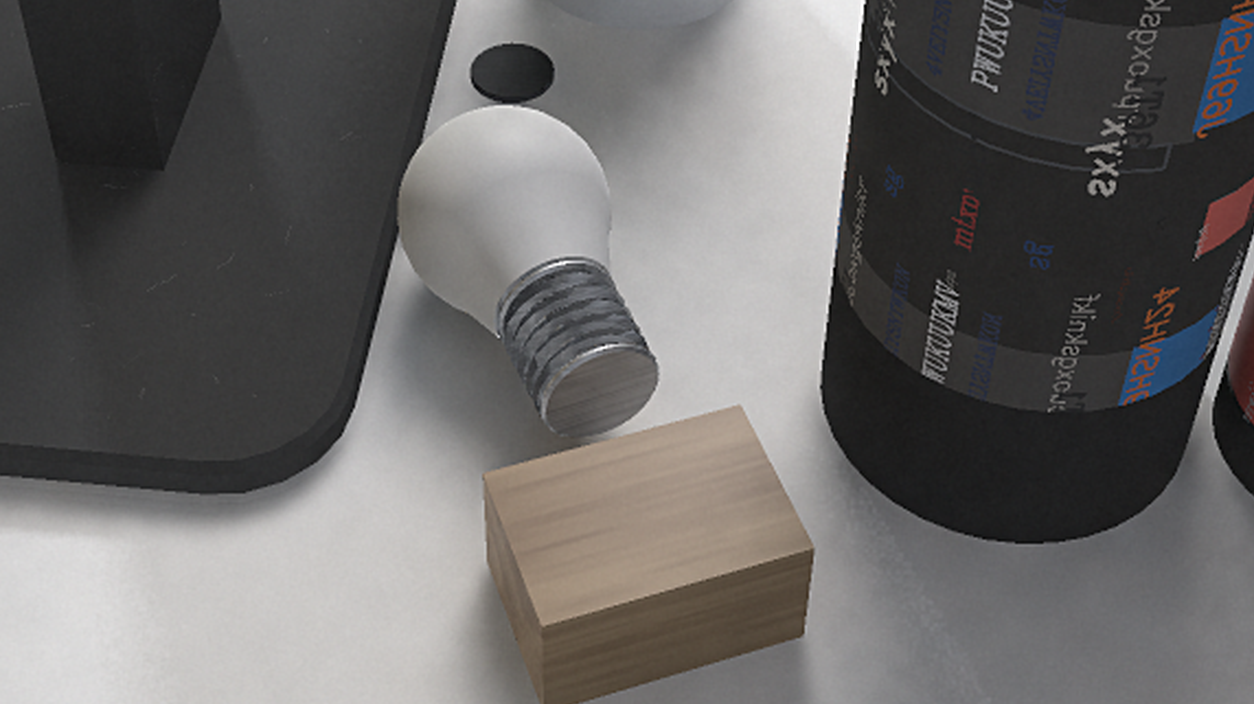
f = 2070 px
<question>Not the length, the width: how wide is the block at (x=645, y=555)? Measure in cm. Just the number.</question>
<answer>5.7</answer>
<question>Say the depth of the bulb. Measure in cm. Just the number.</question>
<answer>41.4</answer>
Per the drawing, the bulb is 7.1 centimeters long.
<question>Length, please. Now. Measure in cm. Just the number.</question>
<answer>7.1</answer>
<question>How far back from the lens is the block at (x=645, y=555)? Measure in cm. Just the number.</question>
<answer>37.4</answer>
